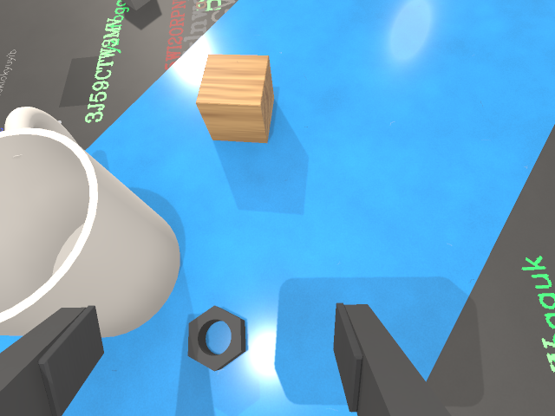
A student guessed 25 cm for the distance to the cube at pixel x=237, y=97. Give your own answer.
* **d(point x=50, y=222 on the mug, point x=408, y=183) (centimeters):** 20.4
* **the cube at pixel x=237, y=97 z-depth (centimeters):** 18.2
